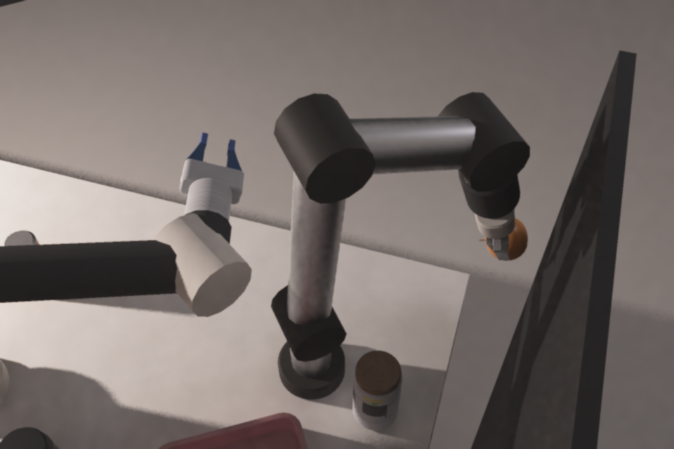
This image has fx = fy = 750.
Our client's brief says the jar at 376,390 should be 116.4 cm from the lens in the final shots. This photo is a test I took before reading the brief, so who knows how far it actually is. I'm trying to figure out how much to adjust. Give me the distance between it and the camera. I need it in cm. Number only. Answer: 104.8
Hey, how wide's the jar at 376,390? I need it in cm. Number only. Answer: 6.7
